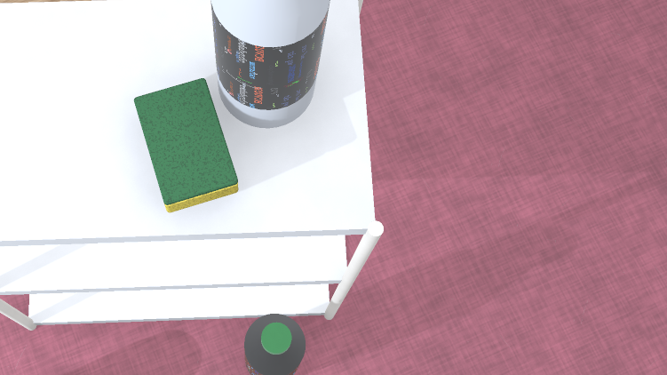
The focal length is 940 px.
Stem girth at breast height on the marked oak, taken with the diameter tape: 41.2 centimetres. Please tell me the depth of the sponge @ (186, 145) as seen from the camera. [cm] 68.4 centimeters
